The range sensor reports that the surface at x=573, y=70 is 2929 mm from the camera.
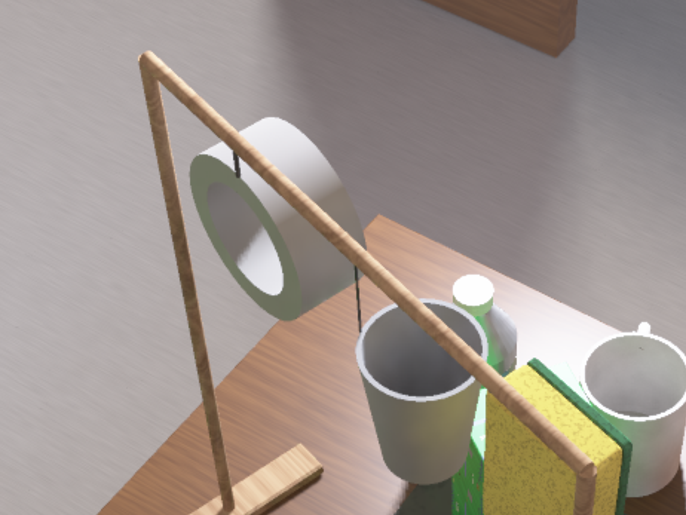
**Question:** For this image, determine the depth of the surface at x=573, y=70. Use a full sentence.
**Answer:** Relative to the camera, the surface at x=573, y=70 sits at a depth of 2929 mm.

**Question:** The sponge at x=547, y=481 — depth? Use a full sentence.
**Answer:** Seen from the camera, the sponge at x=547, y=481 lies at a depth of 861 mm.

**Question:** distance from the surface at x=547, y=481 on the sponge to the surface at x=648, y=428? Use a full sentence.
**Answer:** The direct distance between the surface at x=547, y=481 on the sponge and the surface at x=648, y=428 works out to 461 mm.

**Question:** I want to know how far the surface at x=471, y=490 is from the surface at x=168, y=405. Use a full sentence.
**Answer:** As the crow flies, the surface at x=471, y=490 to the surface at x=168, y=405 is 1297 mm.

